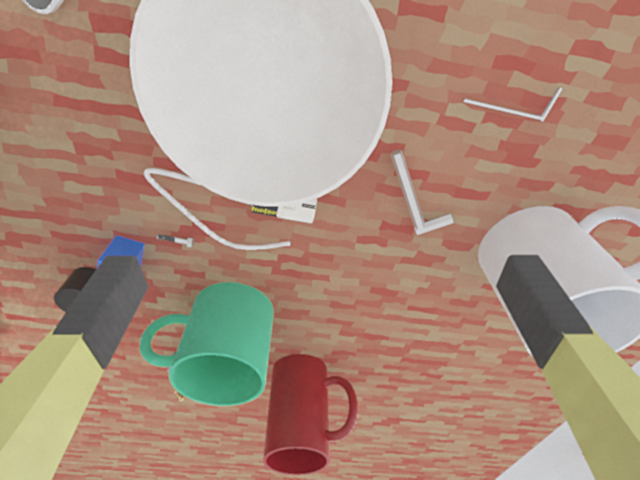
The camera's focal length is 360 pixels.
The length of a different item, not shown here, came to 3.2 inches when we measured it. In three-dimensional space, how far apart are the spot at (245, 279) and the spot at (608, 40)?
Around 13.4 inches.
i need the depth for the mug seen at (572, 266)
Around 10.2 inches.
